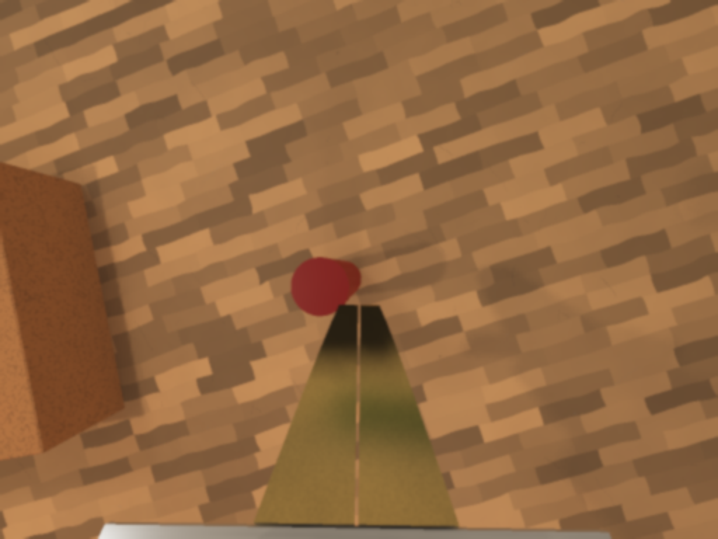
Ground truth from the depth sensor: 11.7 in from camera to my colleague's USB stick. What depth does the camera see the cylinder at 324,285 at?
5.4 in

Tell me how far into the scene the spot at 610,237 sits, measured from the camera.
8.4 in

